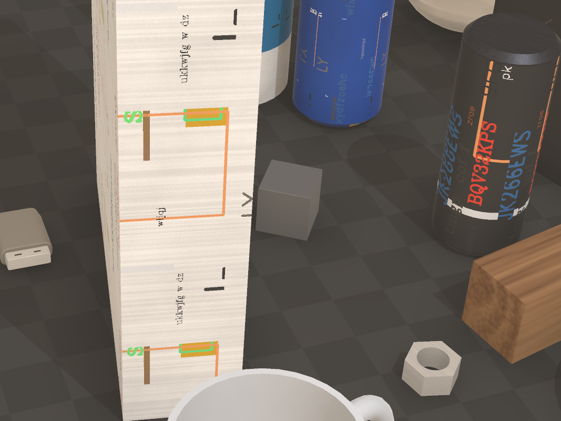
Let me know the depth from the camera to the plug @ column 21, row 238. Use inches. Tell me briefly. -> About 27.6 inches.
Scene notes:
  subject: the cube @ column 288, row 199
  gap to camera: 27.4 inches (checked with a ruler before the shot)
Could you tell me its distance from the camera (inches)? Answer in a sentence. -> That's given as 27.4 inches.
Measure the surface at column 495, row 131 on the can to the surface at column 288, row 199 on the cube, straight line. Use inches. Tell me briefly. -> 4.7 inches
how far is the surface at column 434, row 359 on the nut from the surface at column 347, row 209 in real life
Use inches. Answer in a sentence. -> It comes to 5.3 inches.
